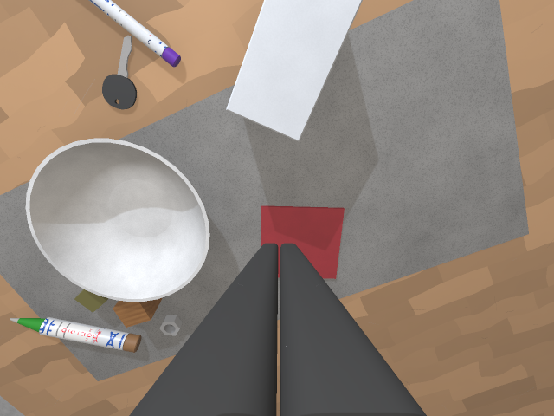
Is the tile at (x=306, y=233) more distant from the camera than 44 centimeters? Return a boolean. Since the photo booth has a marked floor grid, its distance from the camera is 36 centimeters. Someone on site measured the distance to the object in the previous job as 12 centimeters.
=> False
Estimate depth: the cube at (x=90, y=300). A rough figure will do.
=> 37 centimeters
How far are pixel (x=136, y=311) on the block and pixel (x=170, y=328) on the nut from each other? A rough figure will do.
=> 8 centimeters
